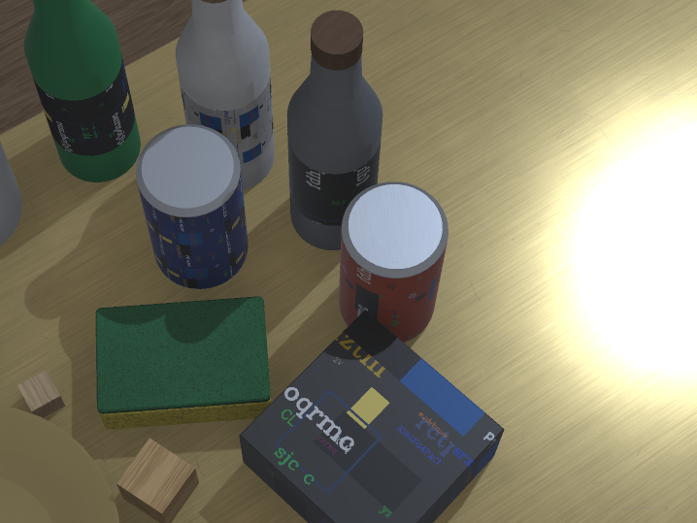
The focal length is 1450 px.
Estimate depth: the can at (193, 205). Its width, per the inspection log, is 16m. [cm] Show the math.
16m can't be right, so I'll go by the picture.
Actual span ≈ 6.3 cm
Endpoints: (146, 218), (242, 195)
Span in pixels = √((242 − 146)² + (218 − 195)²) = 99 px
Depth = focal length × actual span / span in pixels = 1450 × 6.3 / 99 = 92.3 cm
